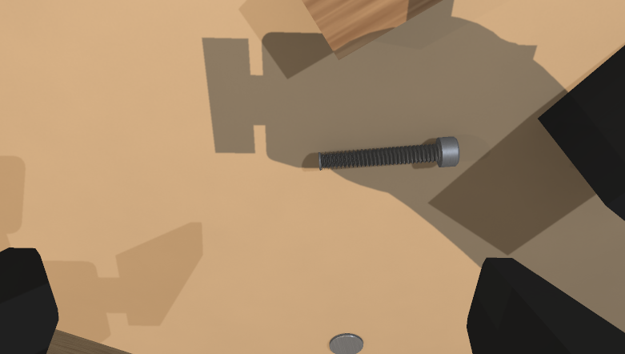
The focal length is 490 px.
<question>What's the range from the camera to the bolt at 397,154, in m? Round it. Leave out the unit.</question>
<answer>0.2</answer>
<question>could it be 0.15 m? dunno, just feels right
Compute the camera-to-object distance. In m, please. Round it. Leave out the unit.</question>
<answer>0.2</answer>
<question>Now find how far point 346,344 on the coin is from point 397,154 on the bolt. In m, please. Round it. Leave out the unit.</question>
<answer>0.14</answer>
